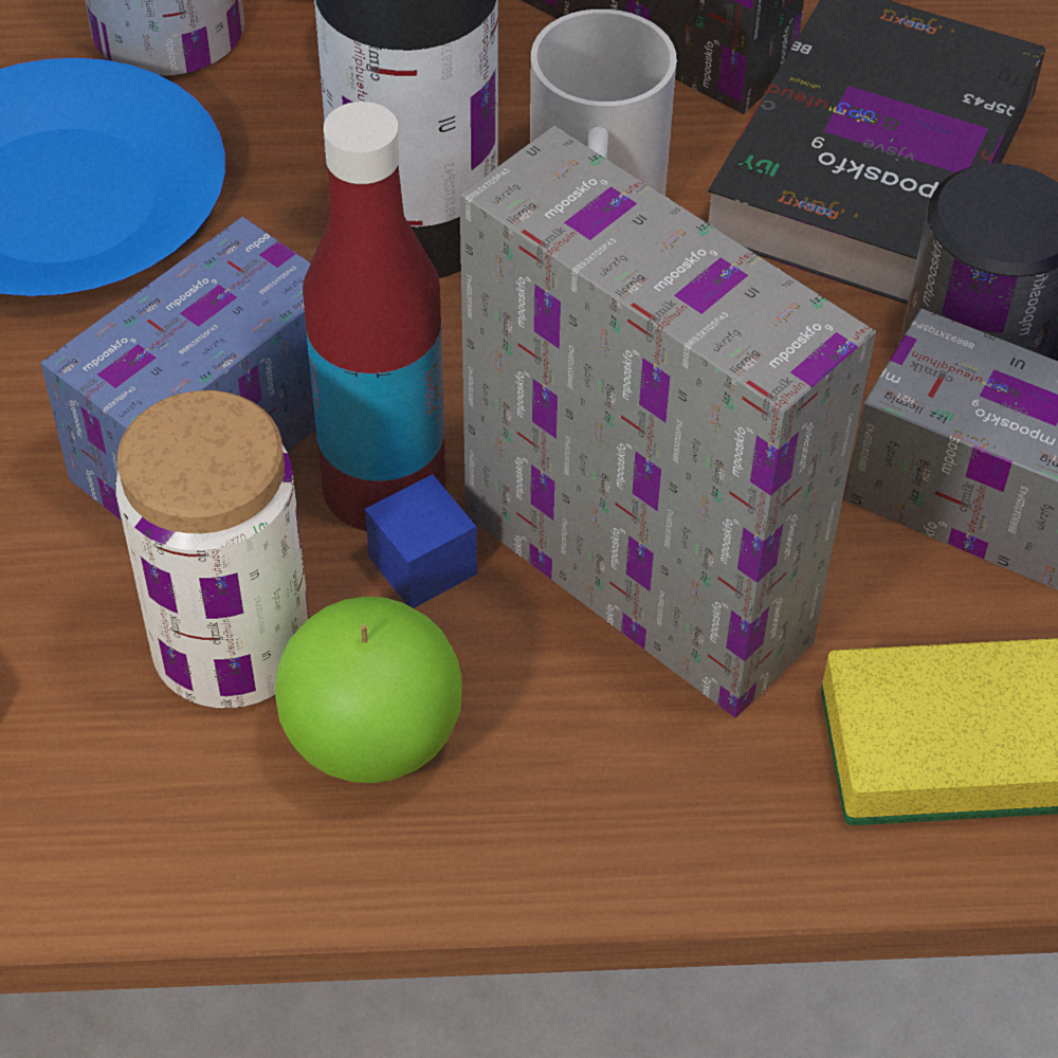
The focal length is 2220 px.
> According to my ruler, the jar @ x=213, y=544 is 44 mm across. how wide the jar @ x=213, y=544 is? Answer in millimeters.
44
